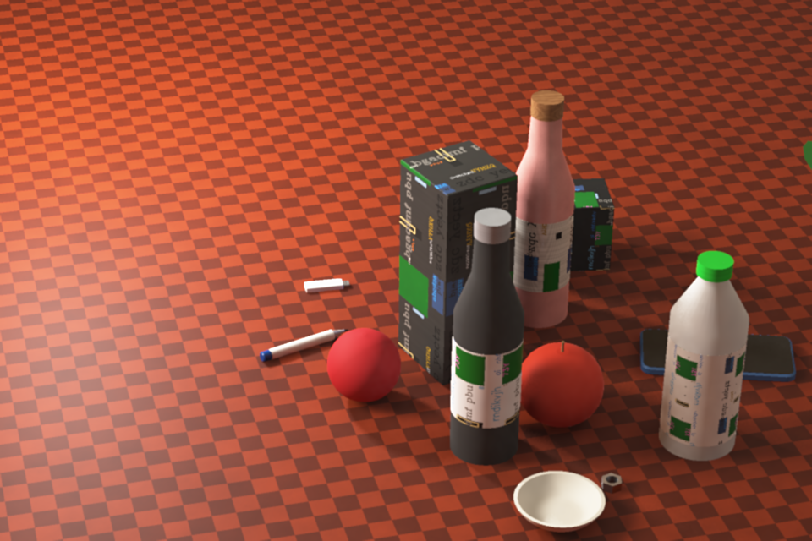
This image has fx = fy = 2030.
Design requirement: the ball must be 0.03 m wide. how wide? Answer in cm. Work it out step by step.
Depth ≈ 180.7 cm
Opposite edges: (327, 365), (400, 365)
Apparent size = 400 - 327 = 73 px
Actual size = depth * apparent size / focal length = 180.7 * 73 / 2030 = 6.5 cm
